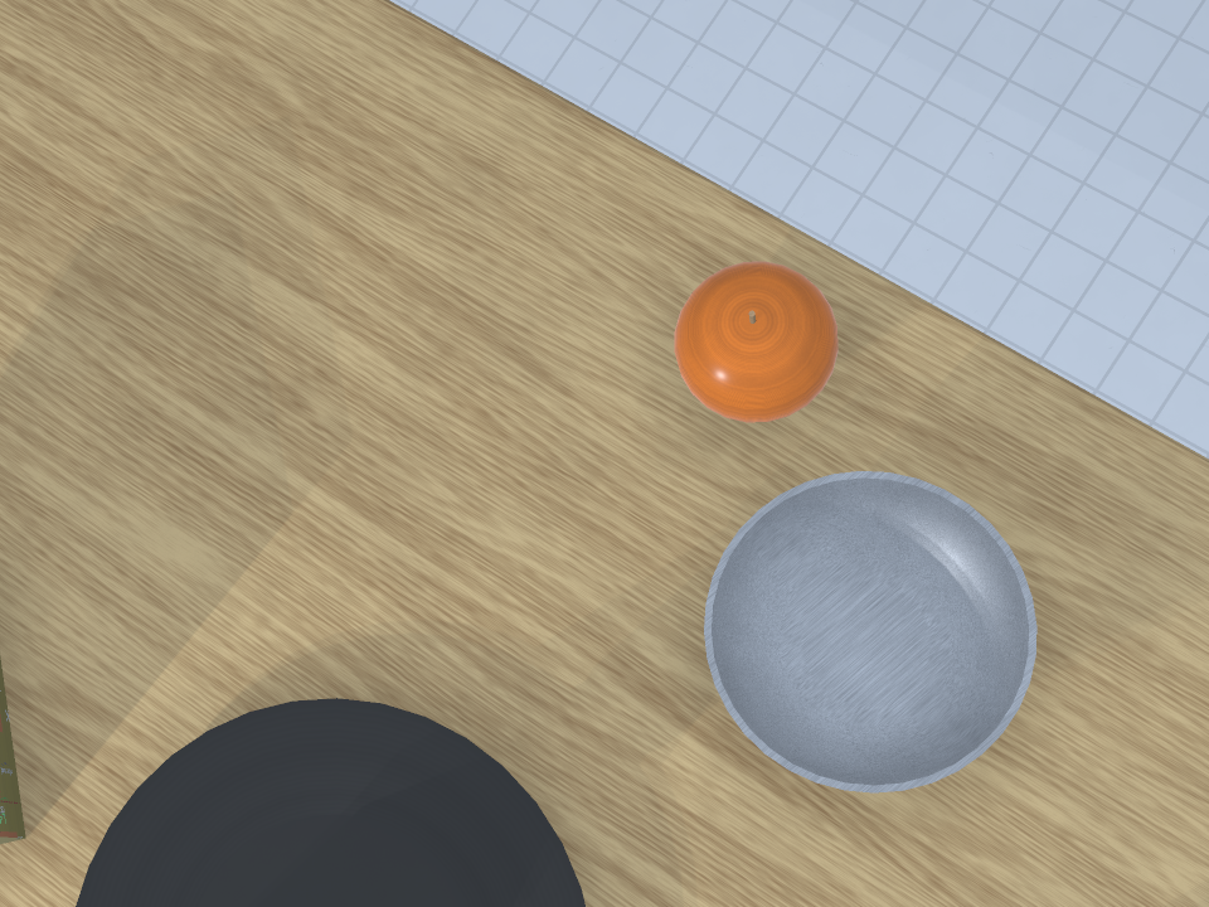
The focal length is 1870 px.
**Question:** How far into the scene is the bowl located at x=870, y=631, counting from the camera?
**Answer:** Roughly 79.6 cm.

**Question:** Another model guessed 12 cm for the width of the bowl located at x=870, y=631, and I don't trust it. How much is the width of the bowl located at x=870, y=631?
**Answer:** roughly 13 cm

